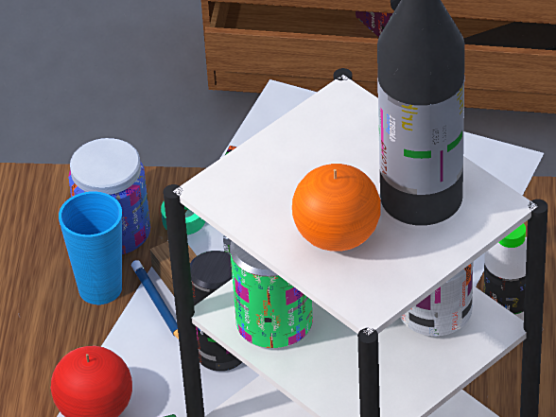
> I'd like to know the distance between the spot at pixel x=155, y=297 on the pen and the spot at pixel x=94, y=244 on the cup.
0.4 ft
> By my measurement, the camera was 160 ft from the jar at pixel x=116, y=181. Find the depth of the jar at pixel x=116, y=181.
About 9 ft, going by the photo. Is 160 ft a typo?
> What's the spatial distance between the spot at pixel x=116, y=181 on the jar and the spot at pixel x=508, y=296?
1.4 ft
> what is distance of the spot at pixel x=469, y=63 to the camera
12.4 ft
